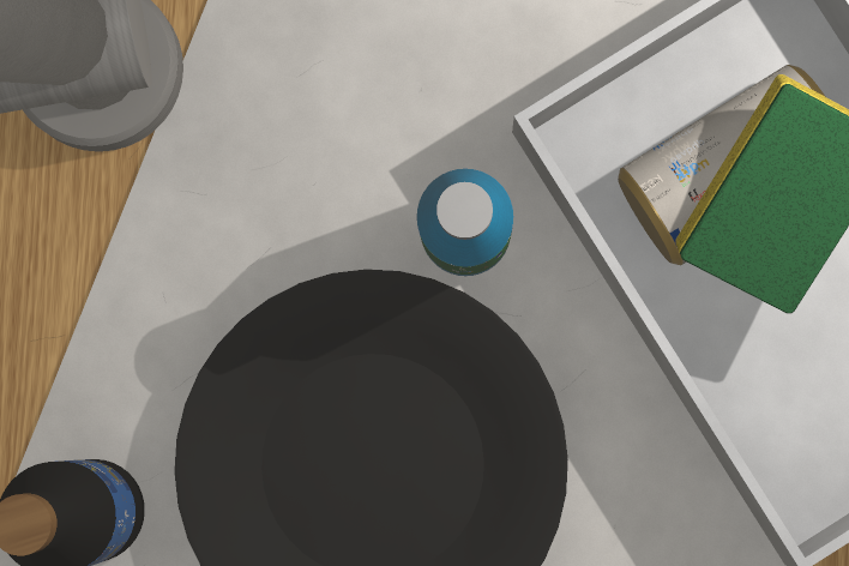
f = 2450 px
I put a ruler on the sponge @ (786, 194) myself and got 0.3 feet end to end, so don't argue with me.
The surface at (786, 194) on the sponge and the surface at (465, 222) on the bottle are 0.5 feet apart.
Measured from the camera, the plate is 3.7 feet away.
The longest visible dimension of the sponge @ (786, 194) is 0.3 feet.
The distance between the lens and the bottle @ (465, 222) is 3.4 feet.
